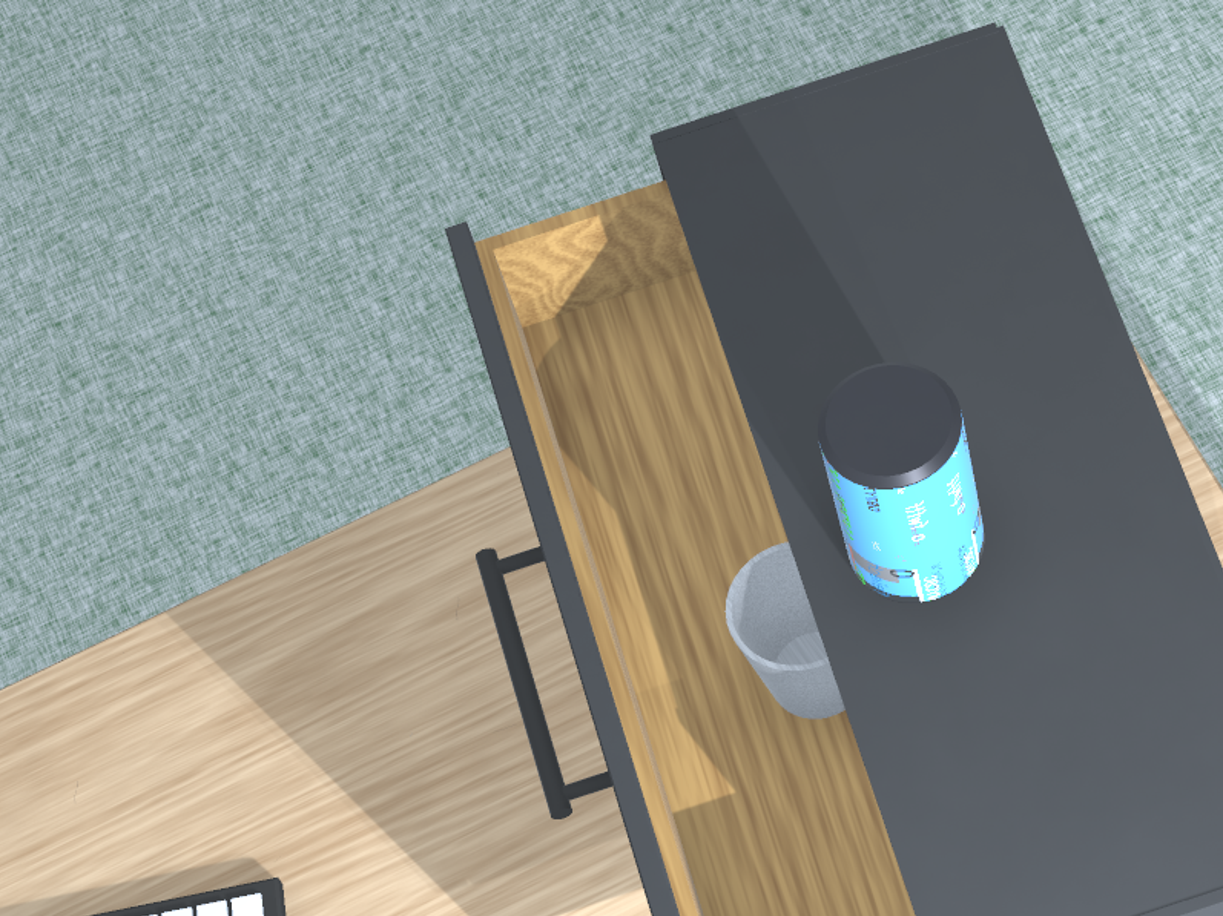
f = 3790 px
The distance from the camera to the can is 171 cm.
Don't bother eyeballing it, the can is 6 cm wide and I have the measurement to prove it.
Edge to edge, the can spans 6 cm.
